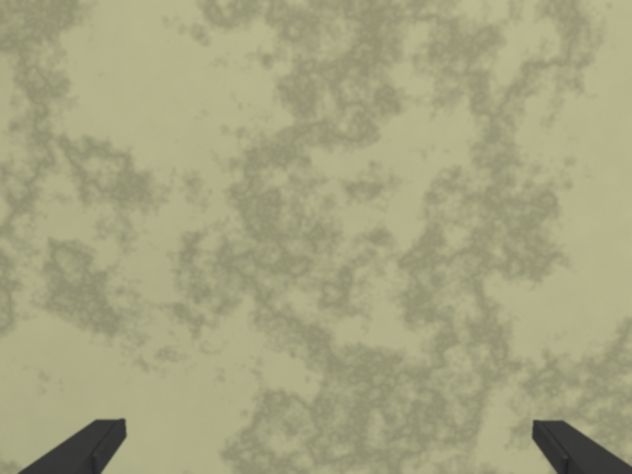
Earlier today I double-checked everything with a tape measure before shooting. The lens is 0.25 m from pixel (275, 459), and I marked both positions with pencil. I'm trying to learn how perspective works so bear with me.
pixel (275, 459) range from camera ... 0.25 m
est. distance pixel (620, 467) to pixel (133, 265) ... 0.202 m
